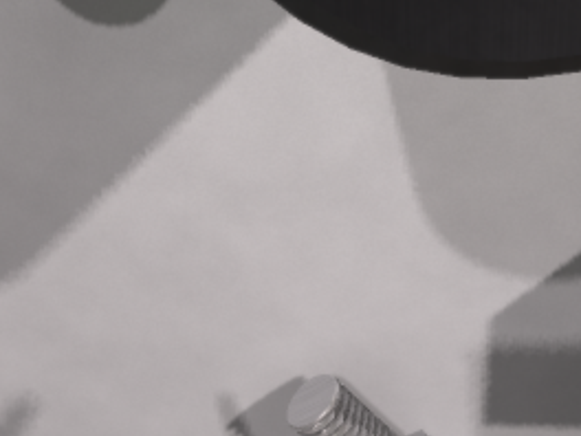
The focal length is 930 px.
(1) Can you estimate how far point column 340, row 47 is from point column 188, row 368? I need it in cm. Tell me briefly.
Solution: Close to 12.2 cm.
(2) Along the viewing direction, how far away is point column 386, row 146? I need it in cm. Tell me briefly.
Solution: 23.7 cm from the camera.
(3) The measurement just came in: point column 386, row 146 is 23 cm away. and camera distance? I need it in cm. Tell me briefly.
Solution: That's 23 cm.
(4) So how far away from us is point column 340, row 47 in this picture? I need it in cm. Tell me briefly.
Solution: That's 21.5 cm.
